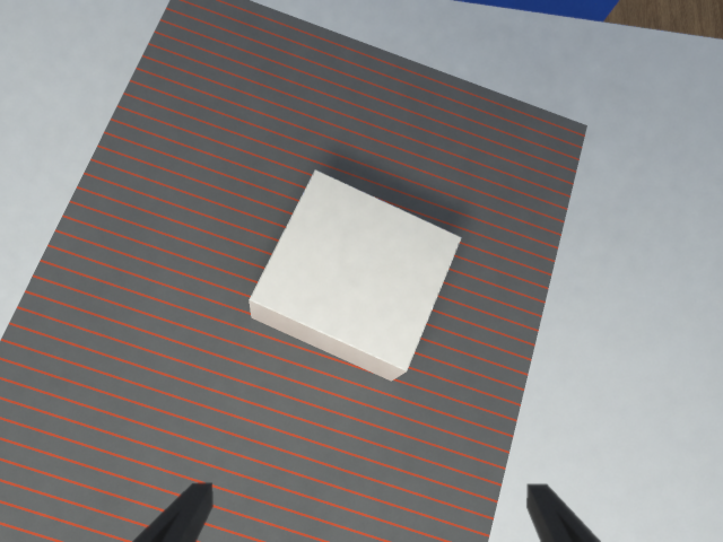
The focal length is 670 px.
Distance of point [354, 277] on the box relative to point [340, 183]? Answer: 58 mm
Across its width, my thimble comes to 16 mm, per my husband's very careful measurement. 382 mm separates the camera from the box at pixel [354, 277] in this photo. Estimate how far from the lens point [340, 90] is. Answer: 471 mm
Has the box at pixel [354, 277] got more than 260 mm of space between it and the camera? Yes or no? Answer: yes
